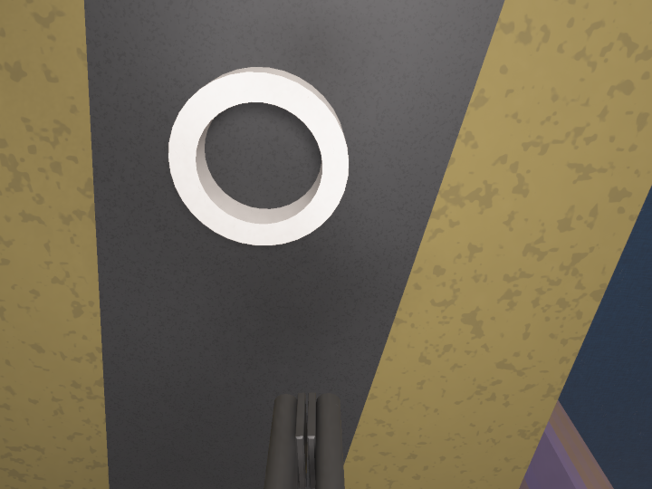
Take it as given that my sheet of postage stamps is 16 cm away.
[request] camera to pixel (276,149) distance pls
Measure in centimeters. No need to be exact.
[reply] Approximately 28 cm.
